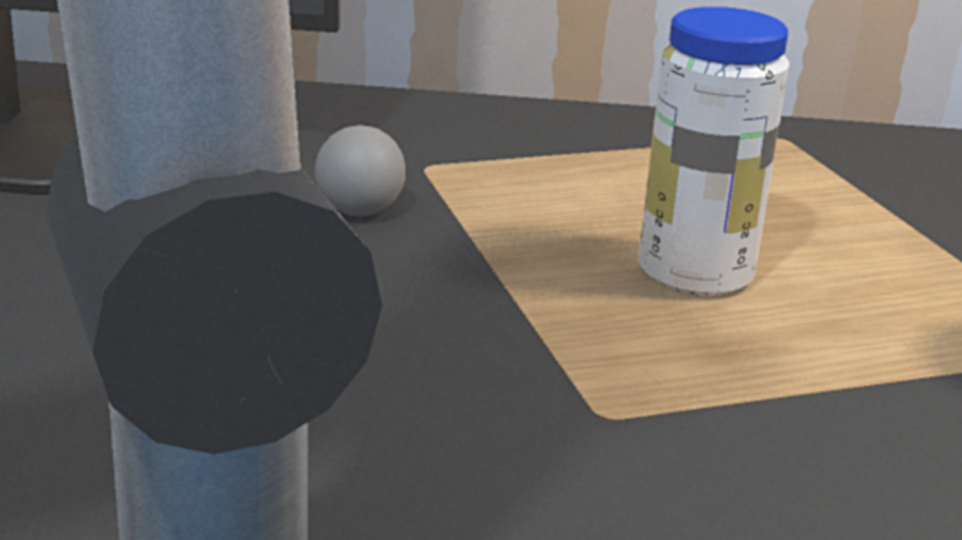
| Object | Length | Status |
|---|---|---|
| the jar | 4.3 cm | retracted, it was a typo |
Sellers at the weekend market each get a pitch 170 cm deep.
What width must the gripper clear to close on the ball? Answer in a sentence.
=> It's about 5.4 cm across.
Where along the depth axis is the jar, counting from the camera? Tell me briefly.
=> Depth: 68.2 cm.
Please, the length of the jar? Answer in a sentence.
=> I make the jar about 16.1 cm.
